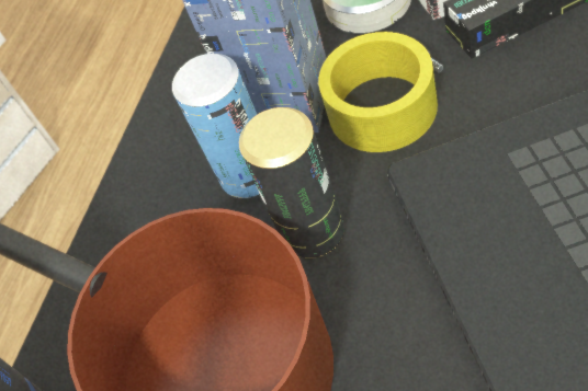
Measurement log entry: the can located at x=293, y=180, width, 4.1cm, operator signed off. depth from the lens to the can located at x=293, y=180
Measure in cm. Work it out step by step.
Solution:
Real size = 4.1 cm (from the question)
Edges: (260, 194), (327, 172)
Size in the image = √((327 - 260)² + (194 - 172)²) = 71 px
Focal length ≈ 800 px
Distance from the camera = focal length × real size / size in the image = 800 × 4.1 / 71 = 46.2 cm
